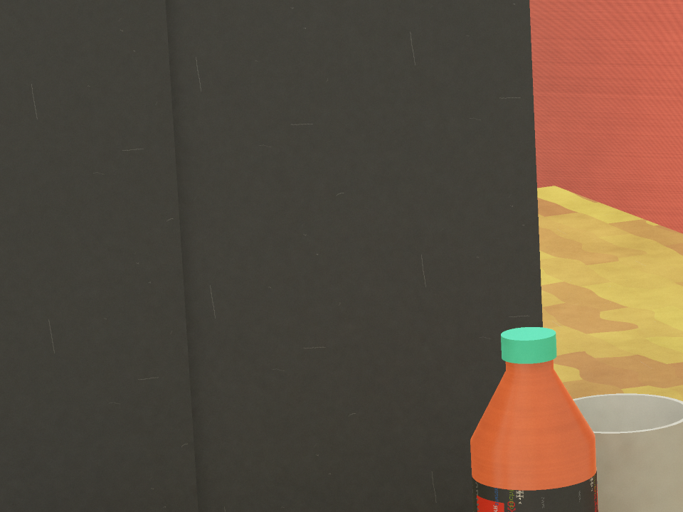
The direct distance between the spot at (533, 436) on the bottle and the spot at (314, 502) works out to 0.19 meters.
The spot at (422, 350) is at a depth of 1.98 meters.
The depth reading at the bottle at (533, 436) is 1.83 meters.
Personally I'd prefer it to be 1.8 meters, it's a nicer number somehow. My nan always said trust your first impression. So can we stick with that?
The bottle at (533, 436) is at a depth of 1.83 meters.
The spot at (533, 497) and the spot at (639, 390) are 0.64 meters apart.
